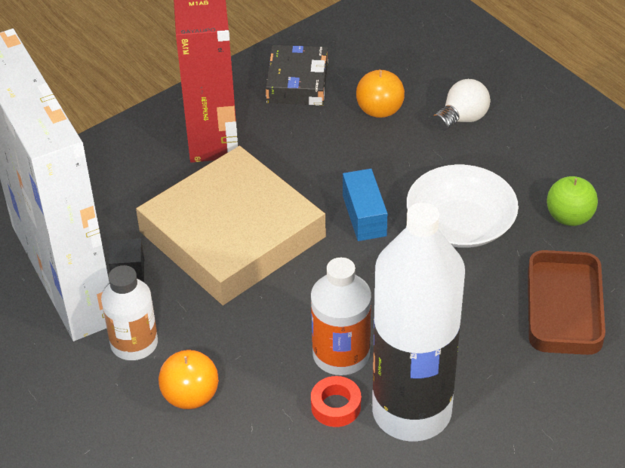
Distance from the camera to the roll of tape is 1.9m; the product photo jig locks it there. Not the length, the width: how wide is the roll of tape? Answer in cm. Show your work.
Distance from the camera = 190.0 cm, as given
Edge pixels: (311, 401), (360, 401)
Apparent span = 360 - 311 = 49 px
Focal length ≈ 1420 px
Physical span = distance from the camera × apparent span / focal length = 190.0 × 49 / 1420 = 6.6 cm
